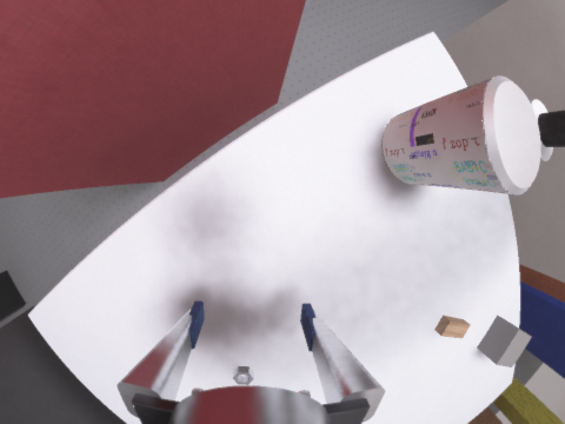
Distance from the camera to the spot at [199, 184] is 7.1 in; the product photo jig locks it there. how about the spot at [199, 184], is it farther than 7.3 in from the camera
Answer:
no
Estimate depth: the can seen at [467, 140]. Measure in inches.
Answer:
3.7 in from the camera.
